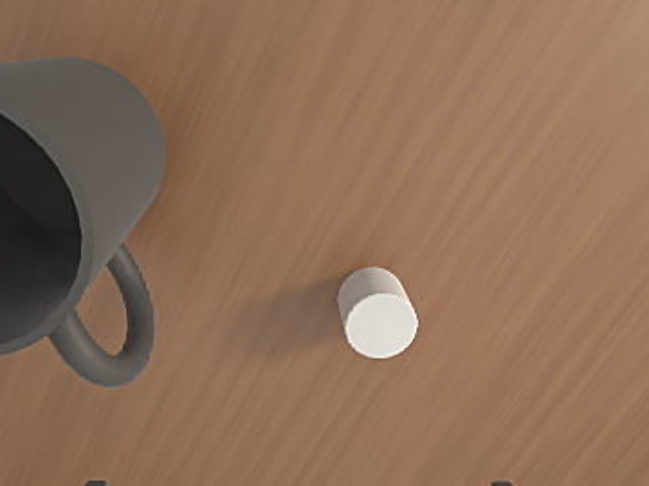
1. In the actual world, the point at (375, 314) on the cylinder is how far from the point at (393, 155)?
The distance is about 0.063 m.
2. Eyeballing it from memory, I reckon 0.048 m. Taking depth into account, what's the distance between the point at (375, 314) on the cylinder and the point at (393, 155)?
Around 0.063 m.
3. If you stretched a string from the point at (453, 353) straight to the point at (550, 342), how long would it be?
Just about 0.044 m.
